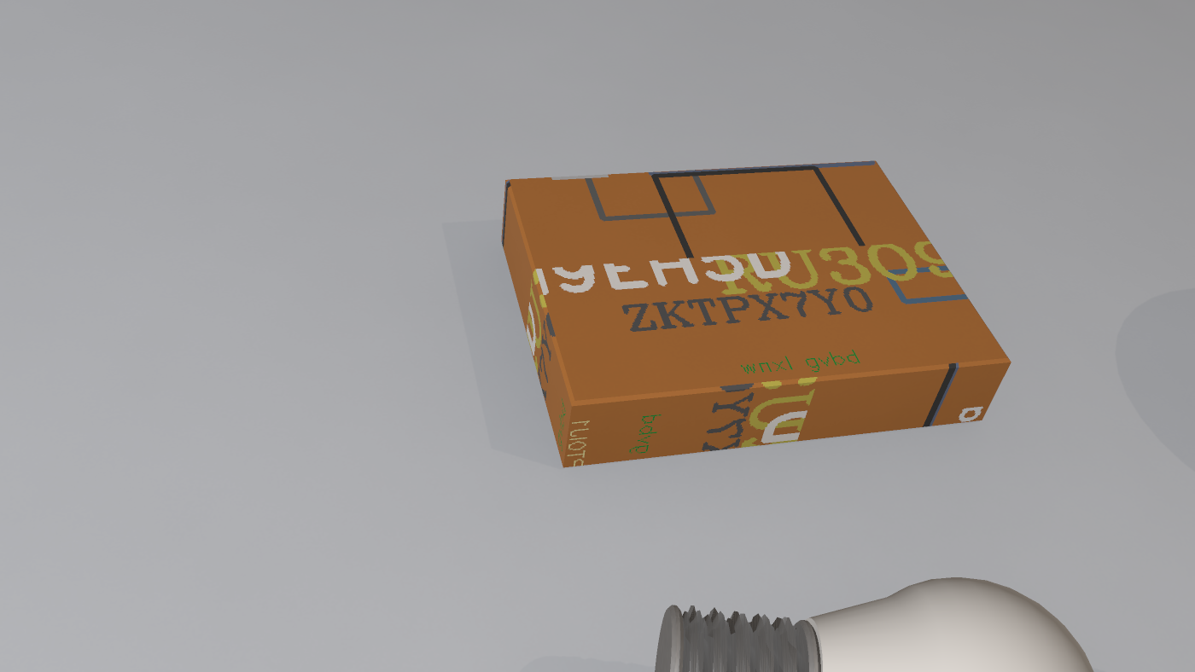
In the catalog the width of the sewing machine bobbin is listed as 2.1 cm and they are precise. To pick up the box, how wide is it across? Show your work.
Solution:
Distance: about 29.7 cm
Opposite edges: (524, 324), (953, 276)
Size in the image = sqrt((953 - 524)^2 + (324 - 276)^2) = 432 px
Focal length: about 1160 px
Actual size = distance * size in the image / focal length = 29.7 * 432 / 1160 = 11.1 cm
